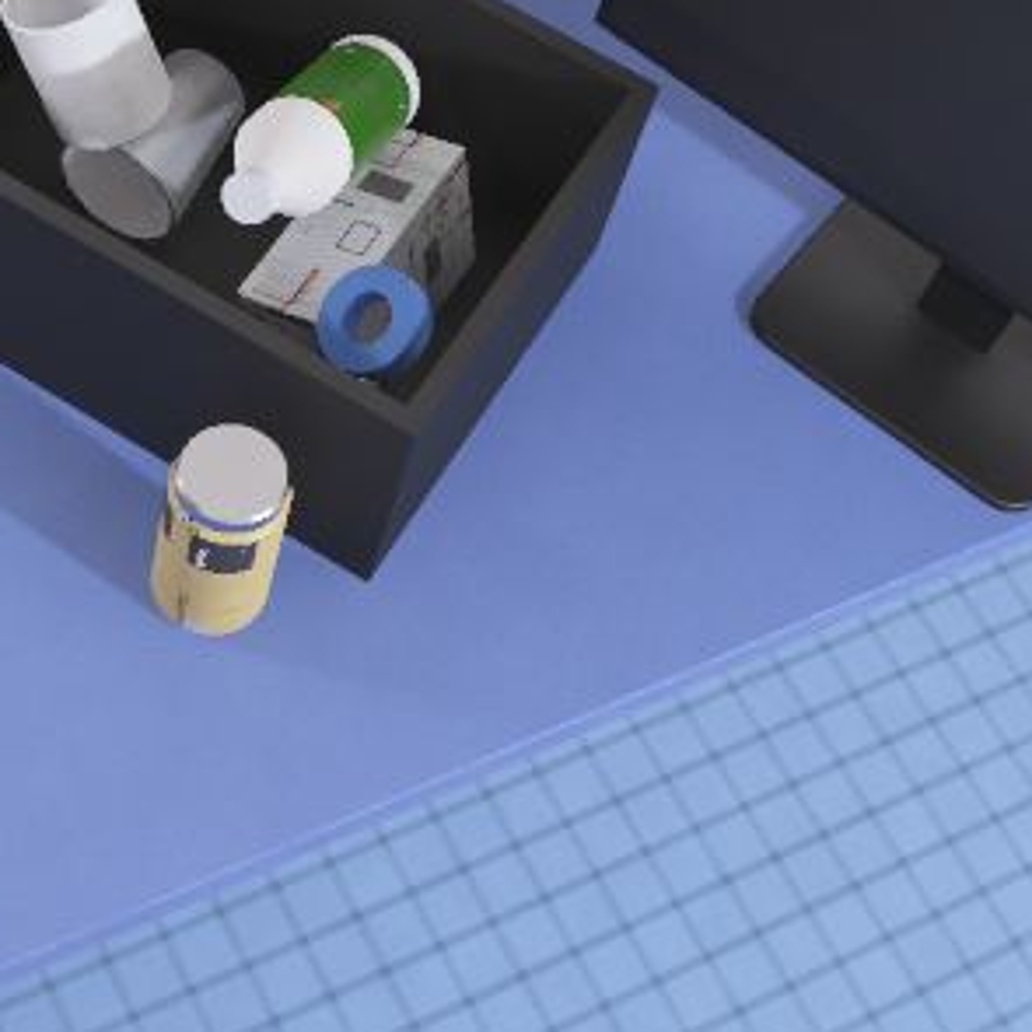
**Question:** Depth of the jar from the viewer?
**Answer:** about 4.4 ft

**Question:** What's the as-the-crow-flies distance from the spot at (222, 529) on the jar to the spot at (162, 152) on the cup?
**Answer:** about 1 ft

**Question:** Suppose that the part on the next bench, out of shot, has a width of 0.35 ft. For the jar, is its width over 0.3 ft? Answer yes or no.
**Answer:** no

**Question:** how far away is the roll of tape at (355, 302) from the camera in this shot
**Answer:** about 4.7 ft

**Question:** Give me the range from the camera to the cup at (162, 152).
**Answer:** about 5 ft

